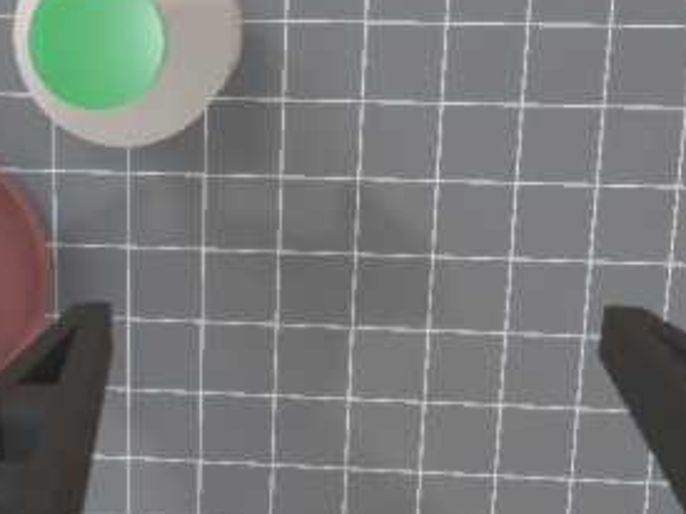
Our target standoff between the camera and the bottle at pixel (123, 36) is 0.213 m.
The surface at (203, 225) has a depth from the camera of 0.367 m.
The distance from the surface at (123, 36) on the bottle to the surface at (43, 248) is 0.136 m.
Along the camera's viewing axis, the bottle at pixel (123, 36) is 0.222 m out.
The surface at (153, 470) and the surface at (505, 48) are 0.196 m apart.
